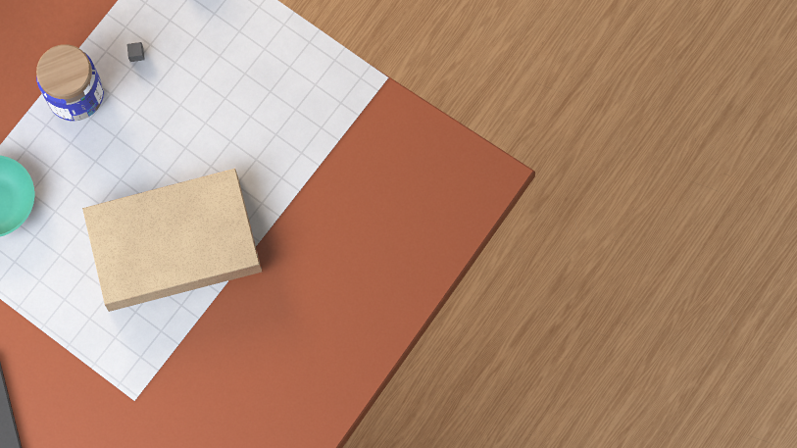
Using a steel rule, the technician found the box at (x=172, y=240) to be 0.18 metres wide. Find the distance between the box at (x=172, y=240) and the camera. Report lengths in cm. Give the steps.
Actual size = 18.0 cm (as stated)
Edge pixels: (157, 188), (184, 291)
Size in pixels = sqrt((184 - 157)**2 + (291 - 188)**2) = 106 px
Focal length ~ 2940 px
Depth = focal length * actual size / size in pixels = 2940 * 18.0 / 106 = 499.2 cm
